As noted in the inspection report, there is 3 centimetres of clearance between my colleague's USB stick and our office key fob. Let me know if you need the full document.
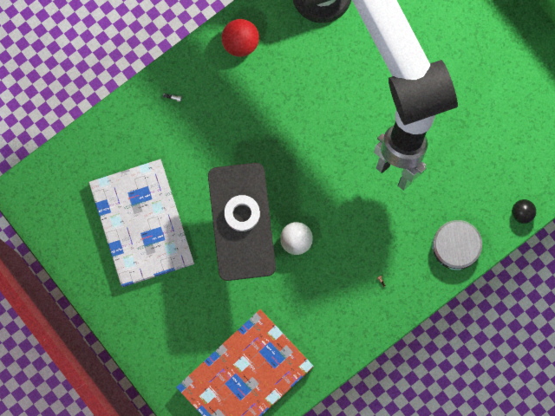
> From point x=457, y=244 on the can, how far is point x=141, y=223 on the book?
55 centimetres.
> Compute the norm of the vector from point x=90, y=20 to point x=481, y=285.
104 centimetres.
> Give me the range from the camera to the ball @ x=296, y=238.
311 centimetres.
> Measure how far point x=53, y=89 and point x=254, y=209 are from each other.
108 centimetres.
